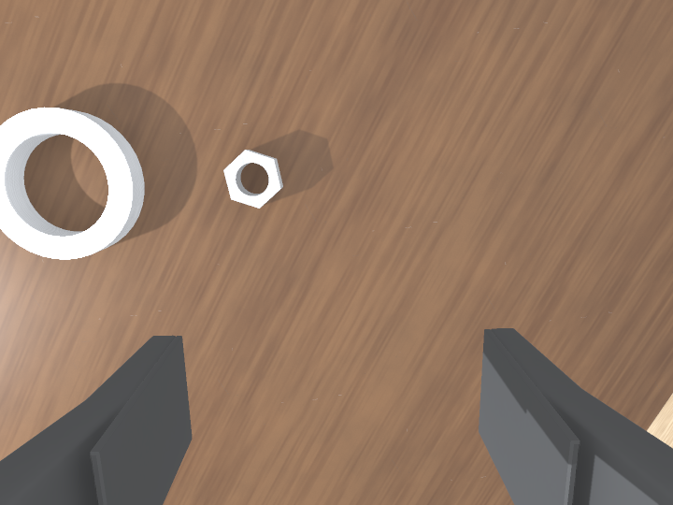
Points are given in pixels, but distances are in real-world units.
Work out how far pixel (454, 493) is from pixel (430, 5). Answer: around 41cm
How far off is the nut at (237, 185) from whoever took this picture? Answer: around 38cm
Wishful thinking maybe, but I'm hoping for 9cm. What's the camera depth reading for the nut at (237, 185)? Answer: around 38cm
